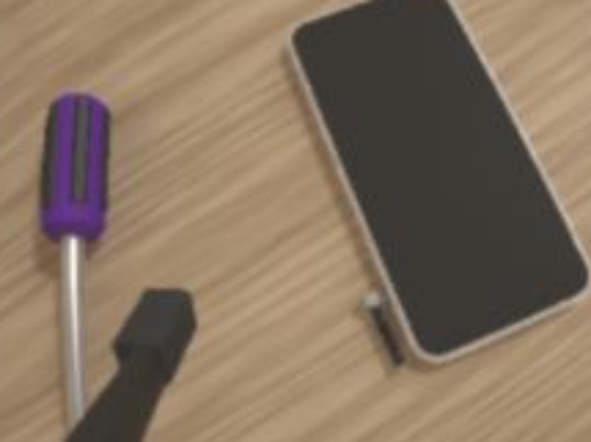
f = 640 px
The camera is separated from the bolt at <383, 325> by 21cm.
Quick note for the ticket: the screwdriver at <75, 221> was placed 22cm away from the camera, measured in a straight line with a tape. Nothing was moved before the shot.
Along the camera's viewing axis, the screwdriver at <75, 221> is 22cm out.
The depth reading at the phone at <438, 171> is 22cm.
